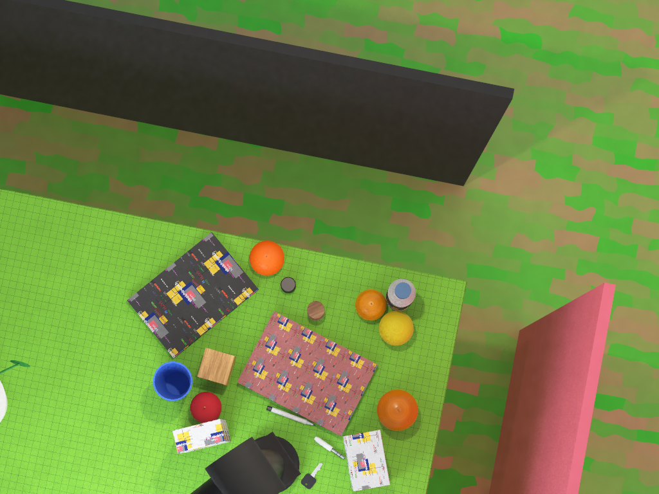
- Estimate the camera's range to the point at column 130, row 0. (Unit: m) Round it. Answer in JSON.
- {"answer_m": 4.2}
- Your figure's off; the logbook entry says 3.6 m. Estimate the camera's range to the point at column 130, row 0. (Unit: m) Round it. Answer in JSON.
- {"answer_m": 3.6}
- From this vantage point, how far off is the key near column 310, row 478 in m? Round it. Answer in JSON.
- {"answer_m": 2.7}
